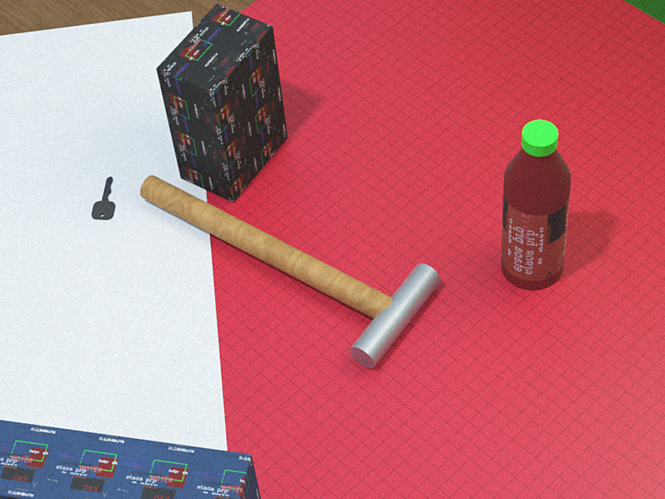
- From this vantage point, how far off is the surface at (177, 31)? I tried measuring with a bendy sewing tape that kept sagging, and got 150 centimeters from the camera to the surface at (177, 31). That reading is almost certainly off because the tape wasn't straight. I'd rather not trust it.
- Around 165.4 centimeters
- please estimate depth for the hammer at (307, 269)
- Around 141.4 centimeters
